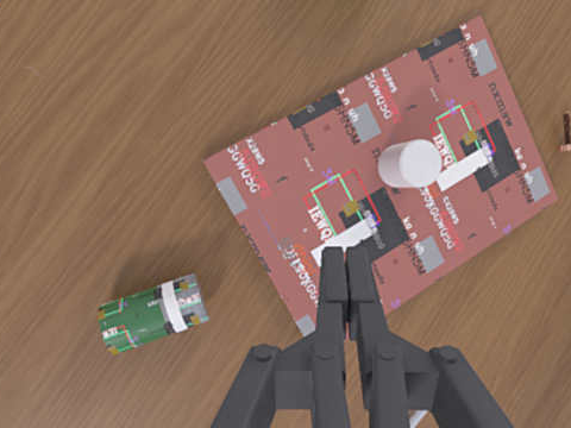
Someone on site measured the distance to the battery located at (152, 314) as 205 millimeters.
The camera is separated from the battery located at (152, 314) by 205 millimeters.
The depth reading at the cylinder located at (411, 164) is 213 millimeters.
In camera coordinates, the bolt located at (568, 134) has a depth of 266 millimeters.
